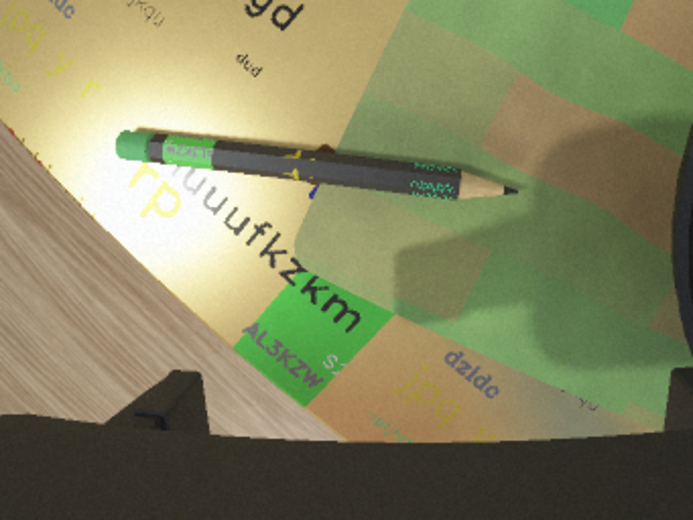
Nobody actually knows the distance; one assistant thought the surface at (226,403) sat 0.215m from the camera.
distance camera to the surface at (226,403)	0.994m.
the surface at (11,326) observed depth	1.028m.
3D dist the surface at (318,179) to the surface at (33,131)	0.099m.
